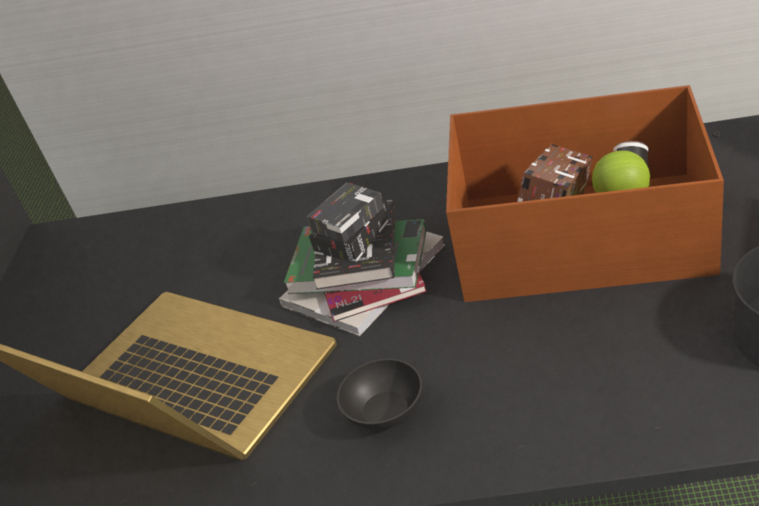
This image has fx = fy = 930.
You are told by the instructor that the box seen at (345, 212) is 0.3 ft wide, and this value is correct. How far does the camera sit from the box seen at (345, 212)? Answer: about 4 ft
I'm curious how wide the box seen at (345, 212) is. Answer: 0.3 ft
